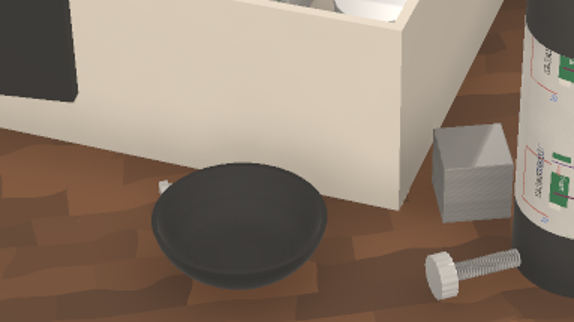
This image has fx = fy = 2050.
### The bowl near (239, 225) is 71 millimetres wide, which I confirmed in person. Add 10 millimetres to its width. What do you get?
81 millimetres

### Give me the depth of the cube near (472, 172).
856 millimetres

